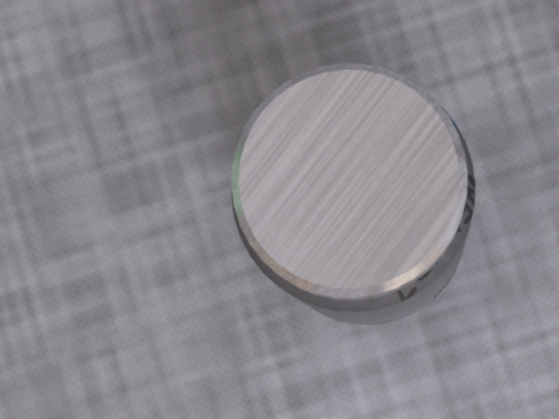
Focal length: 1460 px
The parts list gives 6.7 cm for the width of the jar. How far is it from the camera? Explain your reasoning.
Physical size ~ 6.7 cm (as stated)
Endpoints: (248, 122), (460, 257)
Apparent size = sqrt((460 - 248)**2 + (257 - 122)**2) = 251 px
Depth = focal length * physical size / apparent size = 1460 * 6.7 / 251 = 39.0 cm
